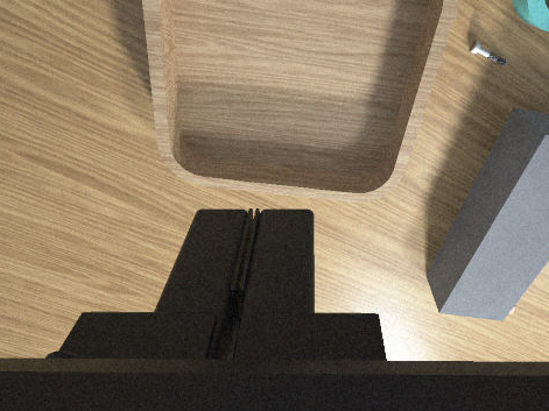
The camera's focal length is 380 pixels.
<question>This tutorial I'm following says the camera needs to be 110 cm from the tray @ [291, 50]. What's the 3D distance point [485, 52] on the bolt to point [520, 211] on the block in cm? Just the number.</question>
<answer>10.4</answer>
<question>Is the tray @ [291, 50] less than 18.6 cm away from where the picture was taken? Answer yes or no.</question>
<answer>no</answer>
